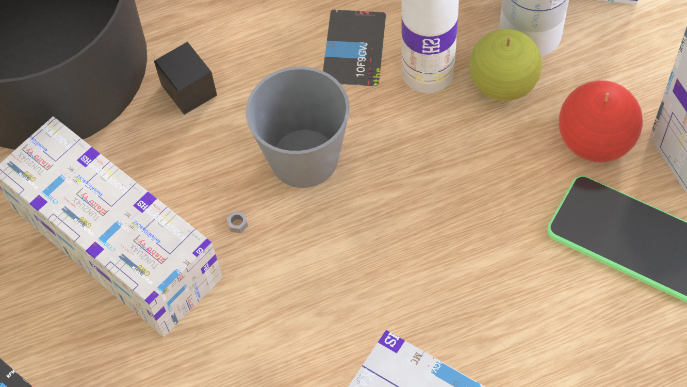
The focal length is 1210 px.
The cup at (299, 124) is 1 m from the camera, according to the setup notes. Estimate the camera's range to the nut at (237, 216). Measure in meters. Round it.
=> That's 0.97 m.
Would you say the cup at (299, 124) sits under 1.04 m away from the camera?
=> Yes.
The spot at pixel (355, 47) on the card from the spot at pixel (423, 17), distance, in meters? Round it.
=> I get 0.12 m.
